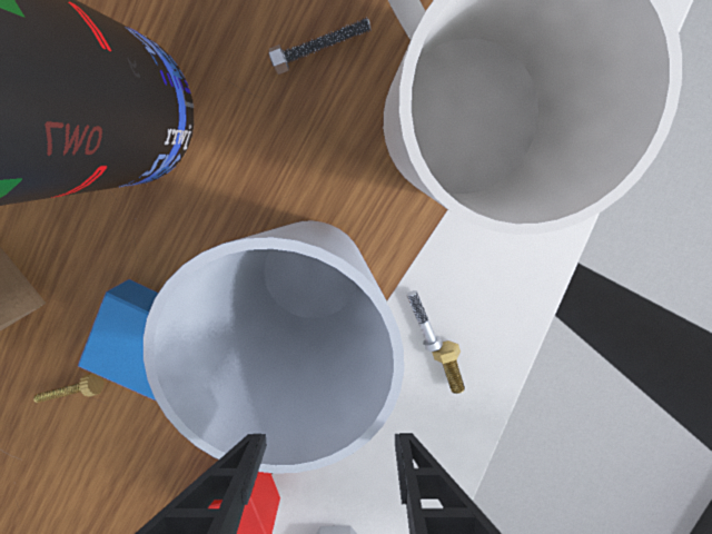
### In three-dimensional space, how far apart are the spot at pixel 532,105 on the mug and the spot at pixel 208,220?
15.9 cm

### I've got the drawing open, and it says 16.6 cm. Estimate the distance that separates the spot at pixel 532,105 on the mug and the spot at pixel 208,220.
16.6 cm

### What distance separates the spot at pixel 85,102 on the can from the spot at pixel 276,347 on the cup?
11.8 cm

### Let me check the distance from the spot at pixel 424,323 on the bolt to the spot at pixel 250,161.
12 cm

